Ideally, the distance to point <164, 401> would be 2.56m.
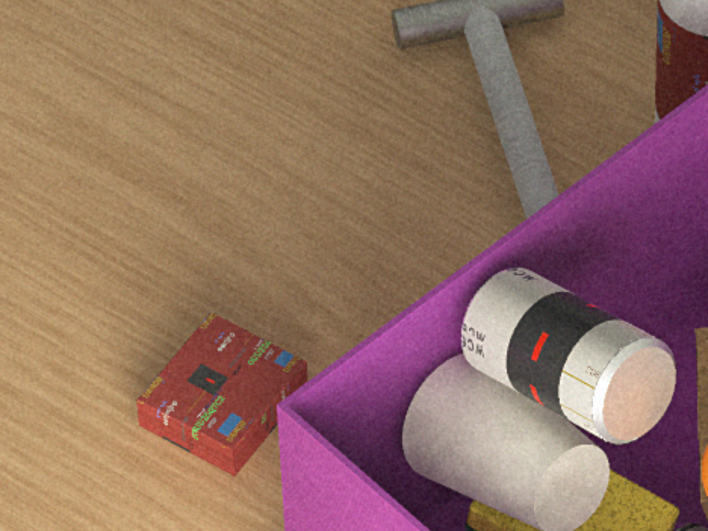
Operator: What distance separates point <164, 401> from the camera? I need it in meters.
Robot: 3.56m
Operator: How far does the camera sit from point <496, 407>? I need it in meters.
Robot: 3.38m
